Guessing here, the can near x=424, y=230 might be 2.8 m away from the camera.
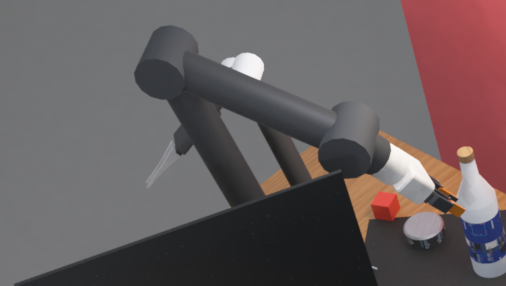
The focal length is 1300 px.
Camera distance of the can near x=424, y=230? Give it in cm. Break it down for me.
Physical size ≈ 8.4 cm
Opposite edges: (405, 237), (443, 224)
Size in pixels = √((443 − 405)² + (237 − 224)²) = 40 px
Depth = focal length × physical size ÷ size in pixels = 1300 × 8.4 ÷ 40 = 273.0 cm
